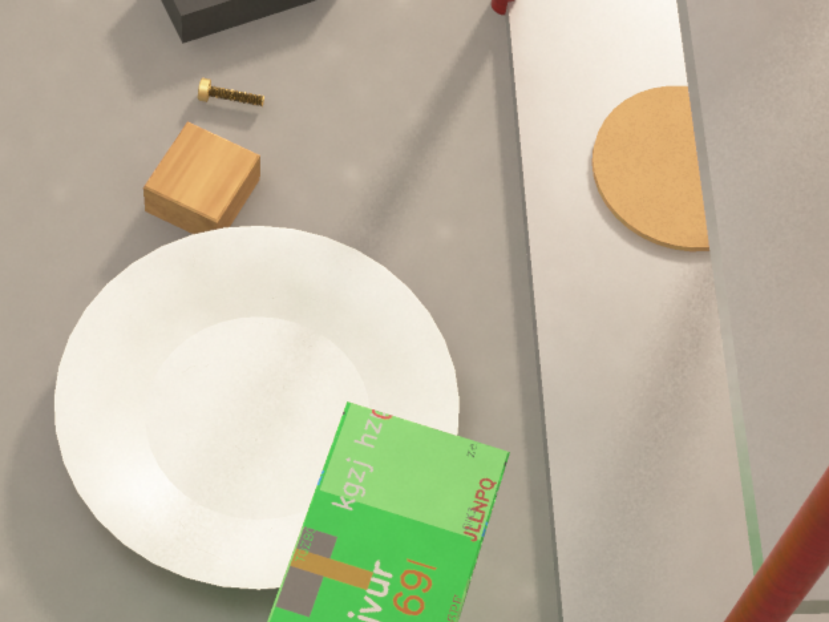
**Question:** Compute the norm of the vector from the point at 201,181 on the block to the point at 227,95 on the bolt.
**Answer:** 6.4 cm.

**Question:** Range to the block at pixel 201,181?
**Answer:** 92.1 cm.

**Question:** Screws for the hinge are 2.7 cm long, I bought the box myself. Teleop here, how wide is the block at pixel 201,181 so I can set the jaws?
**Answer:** 4.4 cm.

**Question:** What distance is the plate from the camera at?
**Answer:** 89.7 cm.

